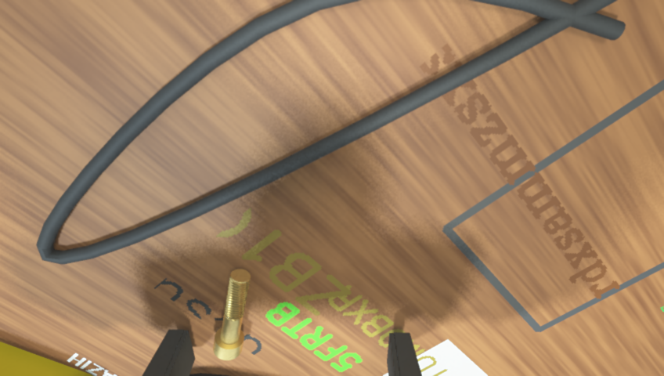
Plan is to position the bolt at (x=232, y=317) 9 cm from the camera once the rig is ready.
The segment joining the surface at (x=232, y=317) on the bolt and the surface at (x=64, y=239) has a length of 5 cm.
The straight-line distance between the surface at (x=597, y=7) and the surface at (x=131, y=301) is 15 cm.
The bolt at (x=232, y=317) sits 12 cm from the camera.
